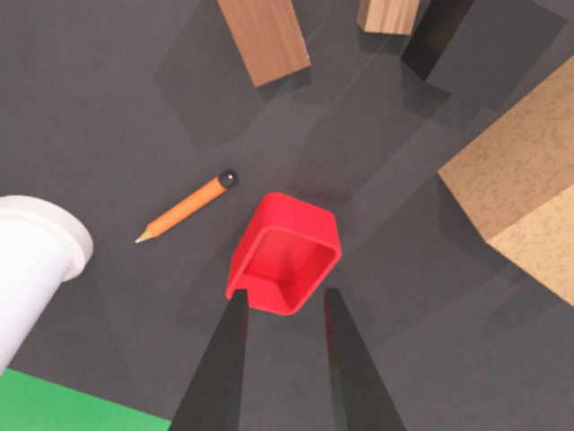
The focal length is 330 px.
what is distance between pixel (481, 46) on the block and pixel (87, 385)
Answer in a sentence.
The Euclidean distance from pixel (481, 46) on the block to pixel (87, 385) measures 0.609m.

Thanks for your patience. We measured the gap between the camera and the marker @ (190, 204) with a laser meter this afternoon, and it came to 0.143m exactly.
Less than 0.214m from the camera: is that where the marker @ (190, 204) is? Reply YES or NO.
YES

